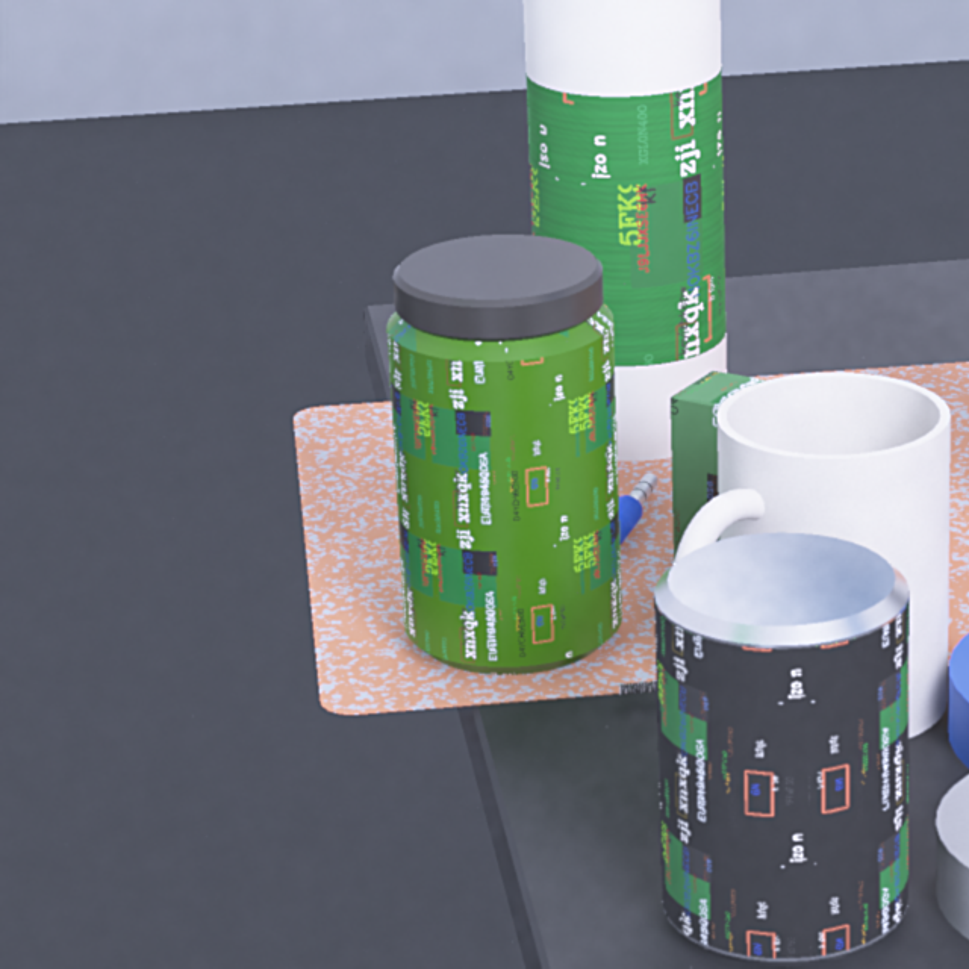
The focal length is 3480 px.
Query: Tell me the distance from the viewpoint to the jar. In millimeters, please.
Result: 1165 mm.
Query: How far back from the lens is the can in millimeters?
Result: 988 mm.
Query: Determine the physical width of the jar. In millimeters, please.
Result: 75 mm.
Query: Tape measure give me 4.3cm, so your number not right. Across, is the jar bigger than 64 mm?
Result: No.
